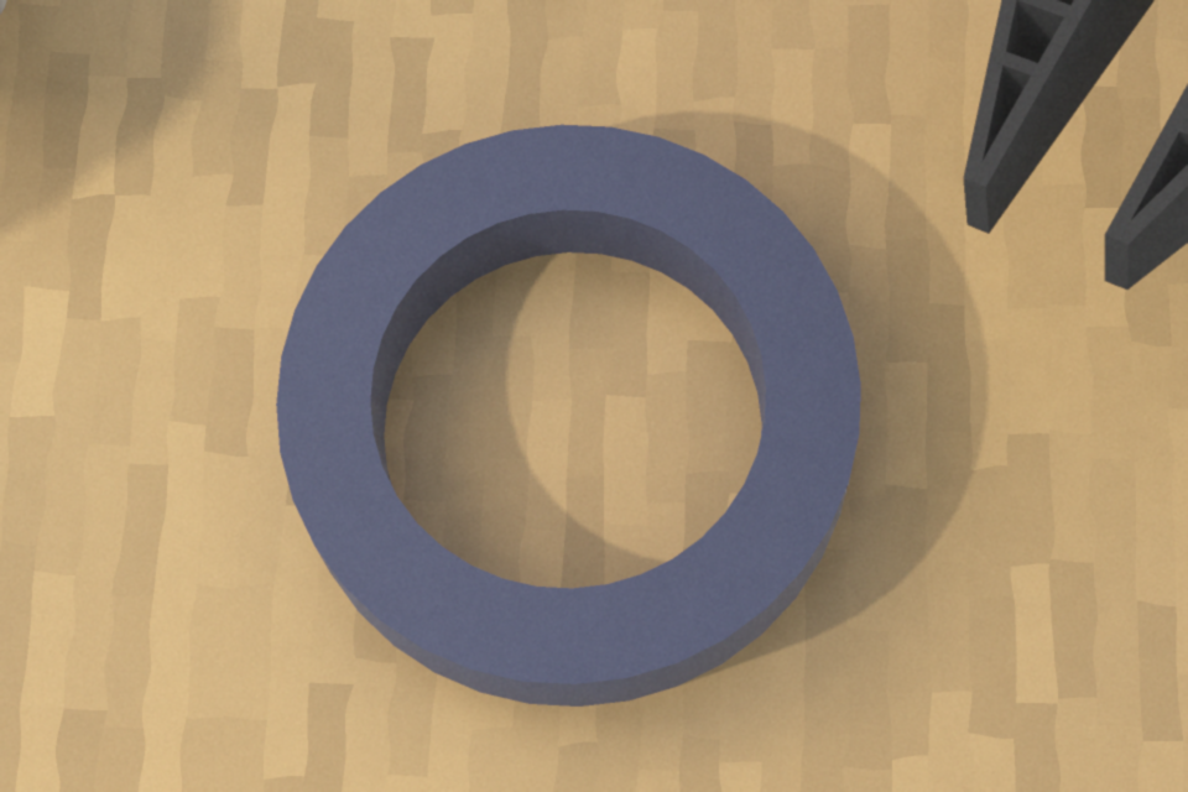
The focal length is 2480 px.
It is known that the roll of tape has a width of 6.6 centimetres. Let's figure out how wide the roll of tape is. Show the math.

True size = 6.6 cm (as stated)
So the width is 6.6 cm.
